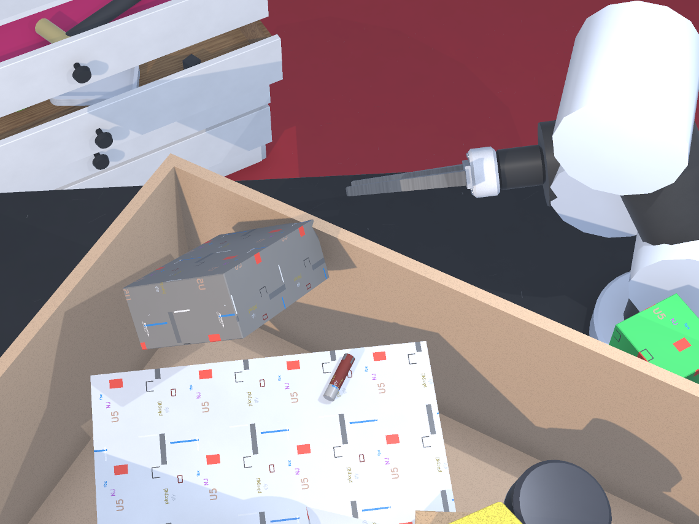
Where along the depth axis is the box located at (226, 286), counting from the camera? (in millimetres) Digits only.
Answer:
958
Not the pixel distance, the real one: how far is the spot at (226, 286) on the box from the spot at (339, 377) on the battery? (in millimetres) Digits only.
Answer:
157
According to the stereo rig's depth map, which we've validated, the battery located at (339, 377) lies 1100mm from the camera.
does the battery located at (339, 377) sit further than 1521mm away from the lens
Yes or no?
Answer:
No.
